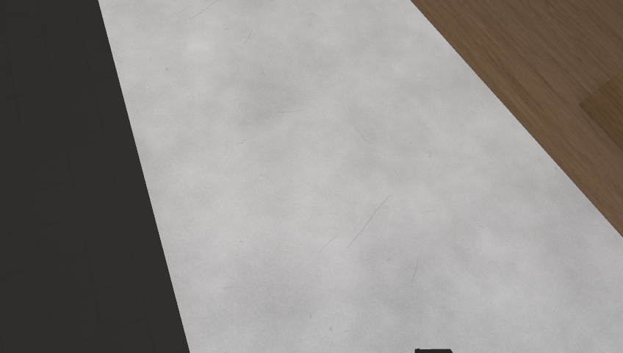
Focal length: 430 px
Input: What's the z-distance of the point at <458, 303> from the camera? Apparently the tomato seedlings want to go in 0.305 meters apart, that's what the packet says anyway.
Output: 0.225 meters
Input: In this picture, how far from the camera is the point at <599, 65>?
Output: 1.541 meters
